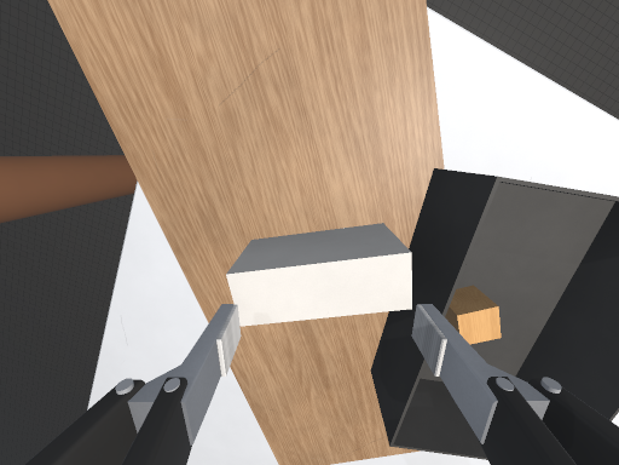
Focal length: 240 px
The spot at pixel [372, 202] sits 18 cm from the camera.
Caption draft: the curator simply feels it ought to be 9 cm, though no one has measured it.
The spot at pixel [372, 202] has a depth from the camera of 18 cm.
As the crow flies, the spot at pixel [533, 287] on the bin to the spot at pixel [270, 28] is 28 cm.
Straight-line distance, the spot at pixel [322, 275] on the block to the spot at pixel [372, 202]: 8 cm.
